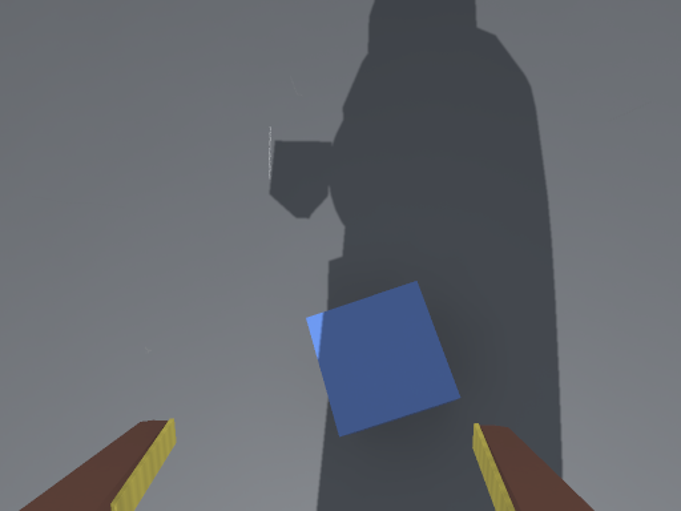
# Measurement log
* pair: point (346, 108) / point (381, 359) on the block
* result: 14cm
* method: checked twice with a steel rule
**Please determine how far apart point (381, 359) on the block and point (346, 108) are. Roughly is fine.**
14cm

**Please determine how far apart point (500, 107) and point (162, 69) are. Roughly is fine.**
19cm

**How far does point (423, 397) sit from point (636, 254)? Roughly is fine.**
12cm

